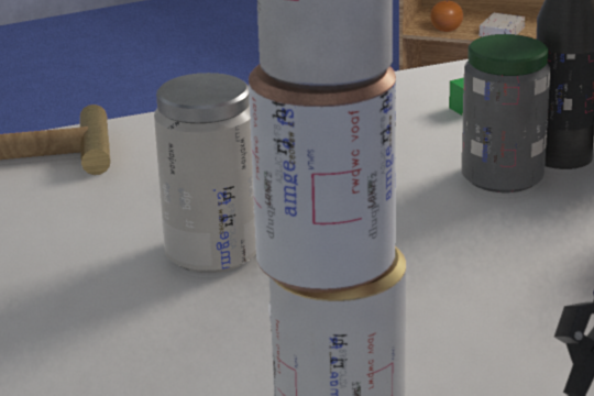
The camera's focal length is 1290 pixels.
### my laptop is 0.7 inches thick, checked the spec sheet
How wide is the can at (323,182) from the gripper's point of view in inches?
2.8

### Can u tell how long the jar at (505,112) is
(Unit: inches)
5.5

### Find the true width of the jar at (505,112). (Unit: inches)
2.9

